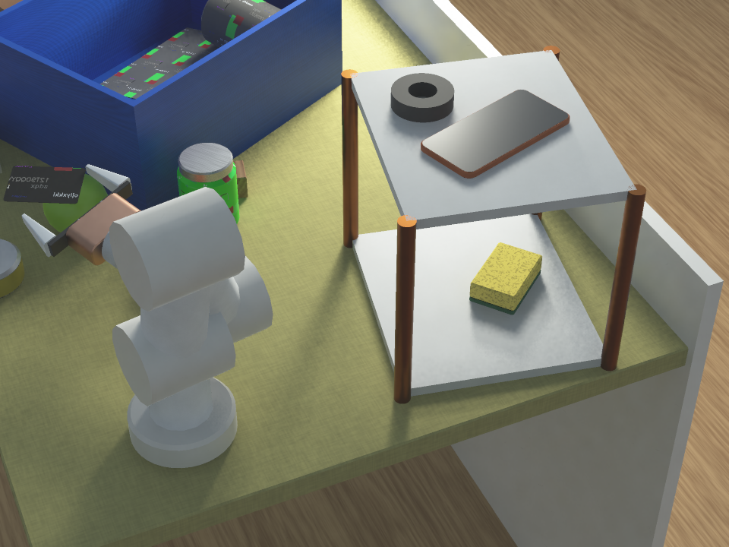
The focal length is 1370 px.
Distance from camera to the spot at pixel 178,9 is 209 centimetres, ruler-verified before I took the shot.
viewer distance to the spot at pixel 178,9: 209 centimetres.
